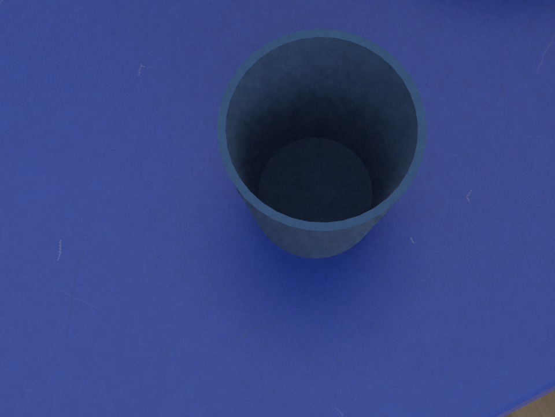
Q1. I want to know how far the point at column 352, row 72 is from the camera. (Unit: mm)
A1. approx. 696 mm

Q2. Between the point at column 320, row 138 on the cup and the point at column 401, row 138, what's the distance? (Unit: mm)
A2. approx. 72 mm

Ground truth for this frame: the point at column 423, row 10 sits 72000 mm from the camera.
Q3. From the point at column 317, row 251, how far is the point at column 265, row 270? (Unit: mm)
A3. approx. 33 mm

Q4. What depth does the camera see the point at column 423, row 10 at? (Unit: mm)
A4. I think there's been a mix-up: it looks like 777 mm, not 72000 mm.

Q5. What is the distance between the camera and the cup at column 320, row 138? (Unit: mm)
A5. approx. 761 mm

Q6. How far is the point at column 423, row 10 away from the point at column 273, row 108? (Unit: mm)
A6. approx. 95 mm

